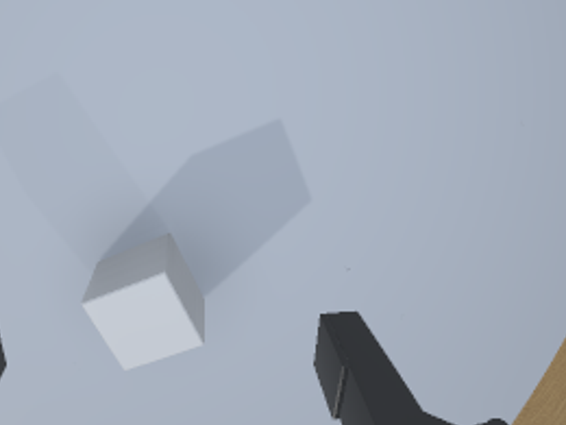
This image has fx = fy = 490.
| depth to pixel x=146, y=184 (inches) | 8.6 |
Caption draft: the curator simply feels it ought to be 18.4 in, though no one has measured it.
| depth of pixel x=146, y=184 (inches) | 8.6 |
